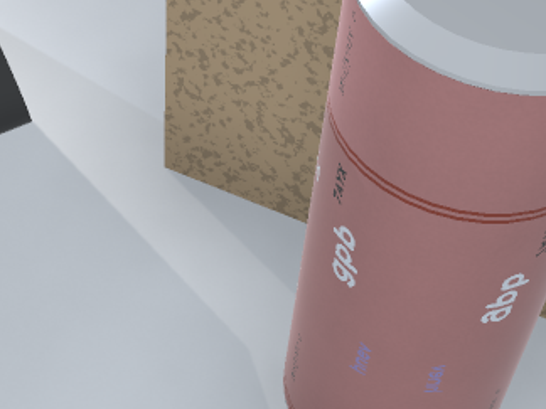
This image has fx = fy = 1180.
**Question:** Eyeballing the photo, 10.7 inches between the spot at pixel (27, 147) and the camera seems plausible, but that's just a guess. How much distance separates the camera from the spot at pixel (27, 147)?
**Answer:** 13.4 inches

